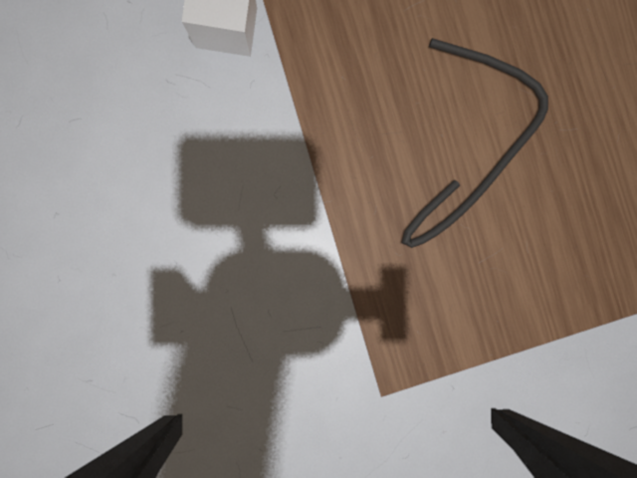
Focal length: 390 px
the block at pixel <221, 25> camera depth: 9 in
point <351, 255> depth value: 10.4 in
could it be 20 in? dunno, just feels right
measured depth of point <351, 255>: 10.4 in
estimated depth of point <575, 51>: 10.7 in
